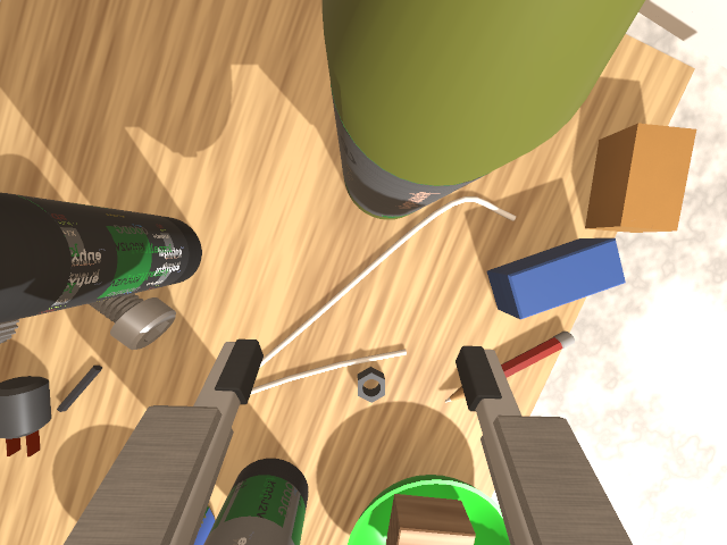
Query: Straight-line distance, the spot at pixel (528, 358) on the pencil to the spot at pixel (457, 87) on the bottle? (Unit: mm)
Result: 202
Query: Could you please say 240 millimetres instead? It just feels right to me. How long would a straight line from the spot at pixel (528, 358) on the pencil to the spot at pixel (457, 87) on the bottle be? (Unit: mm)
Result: 202
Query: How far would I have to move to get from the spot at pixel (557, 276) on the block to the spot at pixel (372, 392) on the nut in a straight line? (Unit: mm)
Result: 143
